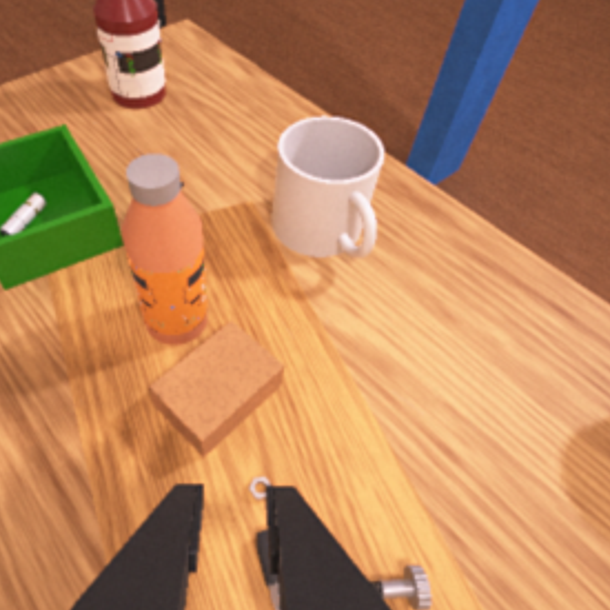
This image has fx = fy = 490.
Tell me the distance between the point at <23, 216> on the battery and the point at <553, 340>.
467 mm
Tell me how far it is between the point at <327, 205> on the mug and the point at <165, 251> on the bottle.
156 mm
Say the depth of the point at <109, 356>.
366 mm
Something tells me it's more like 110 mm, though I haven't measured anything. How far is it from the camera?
366 mm
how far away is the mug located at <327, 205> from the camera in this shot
404 mm
